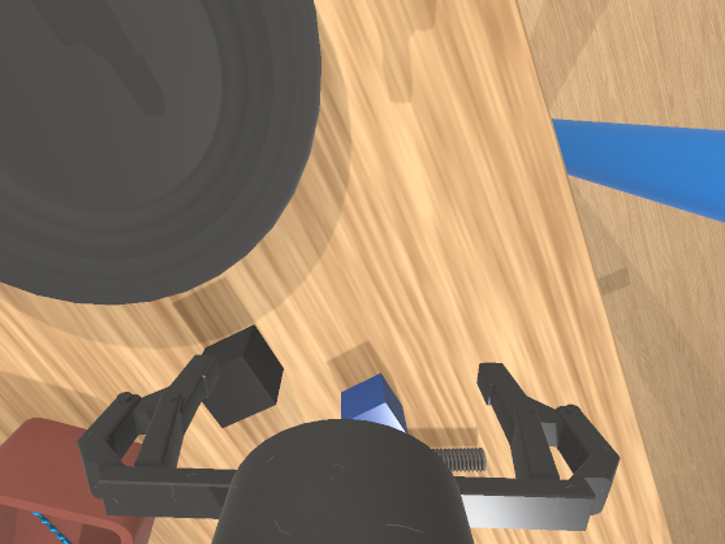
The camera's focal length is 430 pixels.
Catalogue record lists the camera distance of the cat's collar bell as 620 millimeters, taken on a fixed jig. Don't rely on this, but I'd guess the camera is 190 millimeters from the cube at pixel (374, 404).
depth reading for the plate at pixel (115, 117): 226 millimeters
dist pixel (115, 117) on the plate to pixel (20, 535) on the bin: 341 millimeters
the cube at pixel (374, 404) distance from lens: 272 millimeters
